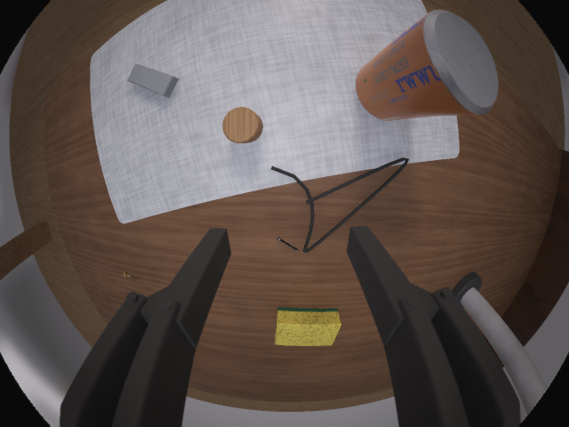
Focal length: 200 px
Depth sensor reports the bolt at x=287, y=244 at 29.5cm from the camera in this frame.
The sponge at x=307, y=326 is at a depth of 31.2cm.
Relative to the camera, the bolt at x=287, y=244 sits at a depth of 29.5cm.
